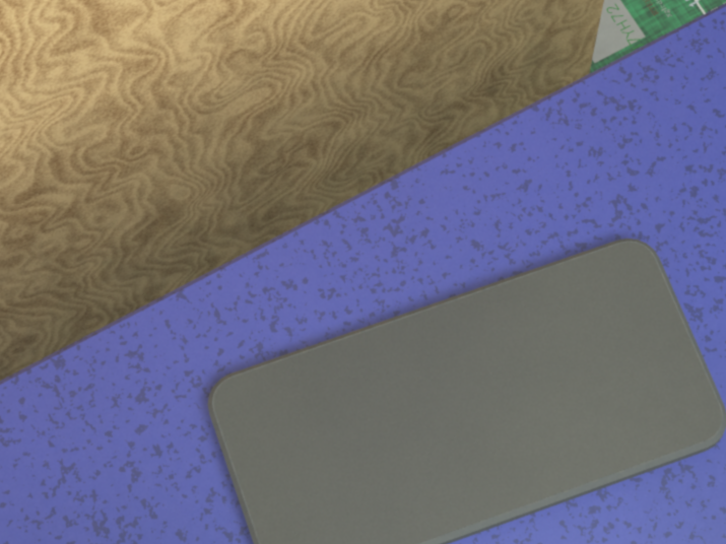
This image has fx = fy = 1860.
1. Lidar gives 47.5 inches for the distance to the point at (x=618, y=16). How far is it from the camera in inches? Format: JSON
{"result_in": 47.5}
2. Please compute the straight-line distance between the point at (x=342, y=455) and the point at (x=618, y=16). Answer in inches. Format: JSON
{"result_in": 32}
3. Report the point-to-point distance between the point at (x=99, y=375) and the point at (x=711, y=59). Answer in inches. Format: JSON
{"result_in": 6.9}
